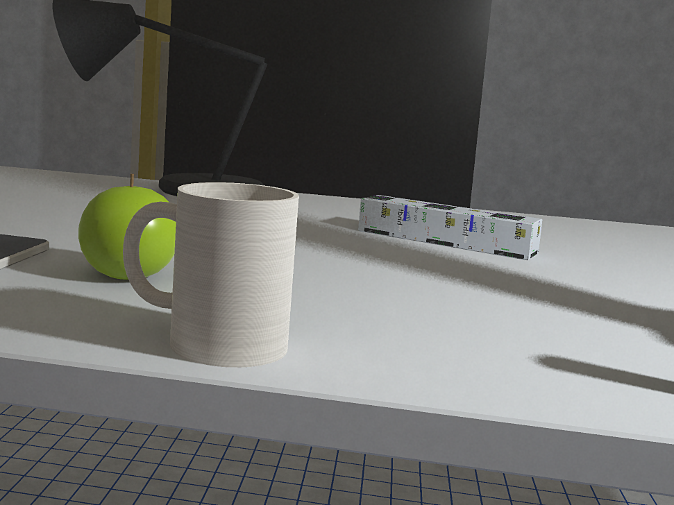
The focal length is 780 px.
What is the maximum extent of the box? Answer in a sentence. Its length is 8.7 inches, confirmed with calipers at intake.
The span of the box along its longest direction is 8.7 inches.
